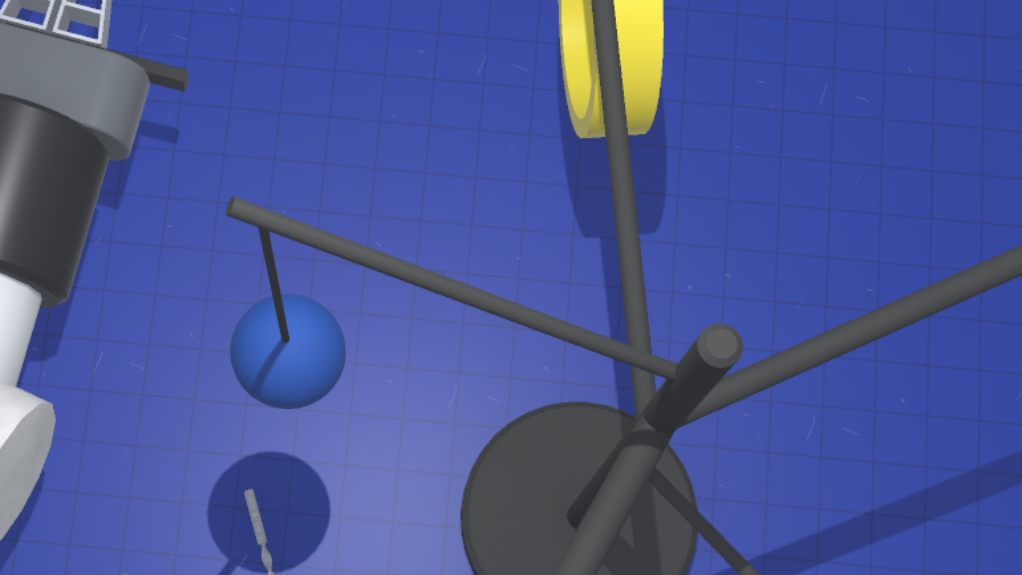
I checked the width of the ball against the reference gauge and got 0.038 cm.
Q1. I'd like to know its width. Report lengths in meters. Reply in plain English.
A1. I think there's been a mix-up: it looks like 0.038 metres, not 0.038 cm.

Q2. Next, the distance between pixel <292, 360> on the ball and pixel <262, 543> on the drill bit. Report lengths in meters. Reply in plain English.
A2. Close to 0.211 metres.

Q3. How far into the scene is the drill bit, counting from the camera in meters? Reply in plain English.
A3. Maybe 0.723 metres.

